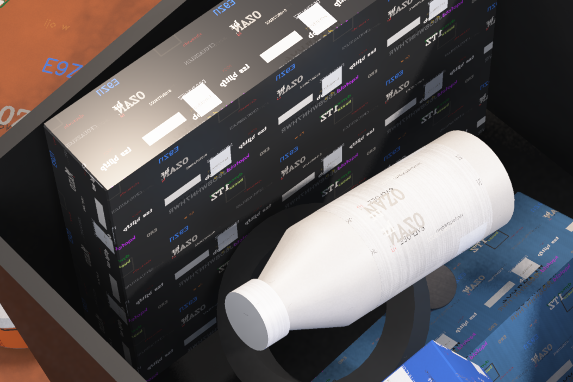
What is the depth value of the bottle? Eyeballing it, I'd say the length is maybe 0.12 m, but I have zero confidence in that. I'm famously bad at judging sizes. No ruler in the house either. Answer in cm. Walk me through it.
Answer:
Real span: about 15.3 cm
Edge pixels: (234, 330), (500, 161)
Span in the image = sqrt((500 - 234)^2 + (330 - 161)^2) = 315 px
Focal length: about 2100 px
Depth = focal length * real span / span in the image = 2100 * 15.3 / 315 = 102.0 cm
